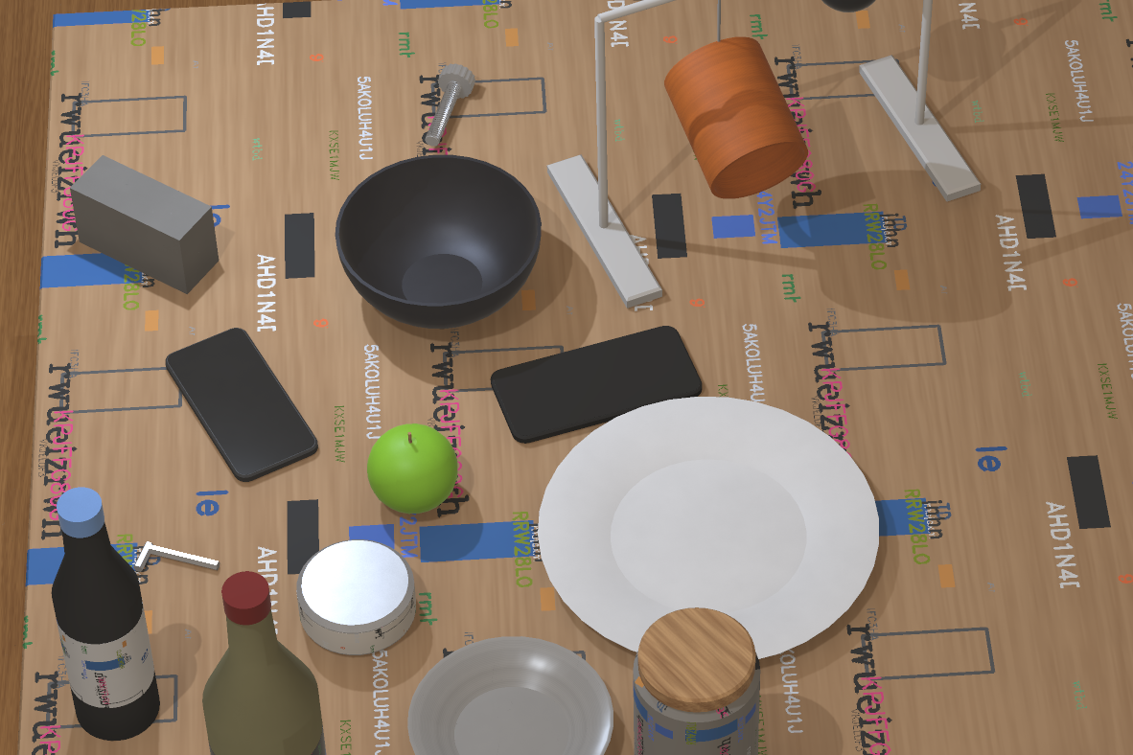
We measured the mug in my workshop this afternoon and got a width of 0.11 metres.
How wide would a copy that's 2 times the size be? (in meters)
0.22
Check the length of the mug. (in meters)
0.17
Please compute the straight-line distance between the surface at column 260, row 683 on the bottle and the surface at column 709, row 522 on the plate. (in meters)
0.67
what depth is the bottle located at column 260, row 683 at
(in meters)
3.39
